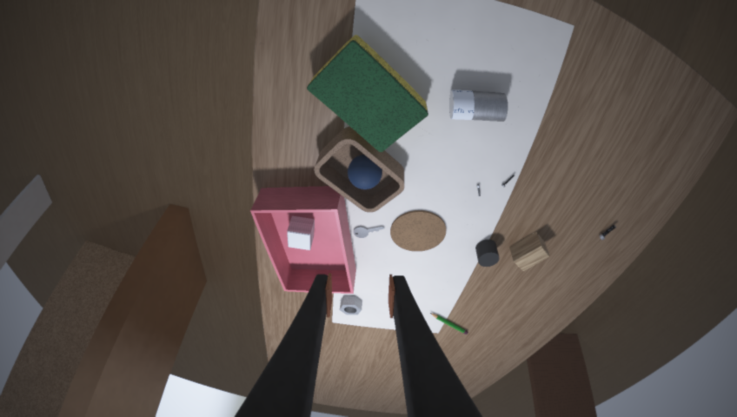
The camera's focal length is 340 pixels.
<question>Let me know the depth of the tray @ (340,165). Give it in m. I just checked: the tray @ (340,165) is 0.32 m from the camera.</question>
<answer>0.32 m</answer>
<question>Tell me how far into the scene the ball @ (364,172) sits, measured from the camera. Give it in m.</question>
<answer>0.288 m</answer>
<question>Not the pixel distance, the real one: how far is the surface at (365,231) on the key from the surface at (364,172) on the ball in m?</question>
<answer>0.105 m</answer>
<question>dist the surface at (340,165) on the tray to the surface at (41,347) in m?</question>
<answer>1.72 m</answer>
